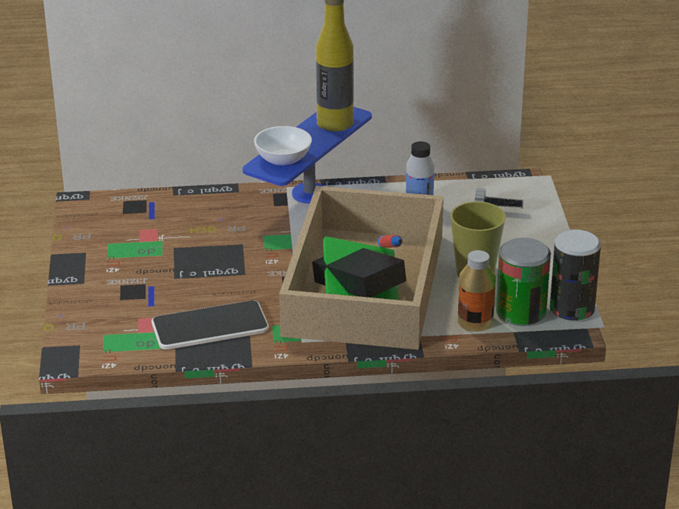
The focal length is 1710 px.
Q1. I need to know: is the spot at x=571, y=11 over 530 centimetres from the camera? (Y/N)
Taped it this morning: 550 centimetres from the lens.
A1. Y.

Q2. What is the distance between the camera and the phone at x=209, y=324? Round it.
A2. 280 centimetres.

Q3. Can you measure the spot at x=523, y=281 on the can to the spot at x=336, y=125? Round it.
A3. 55 centimetres.

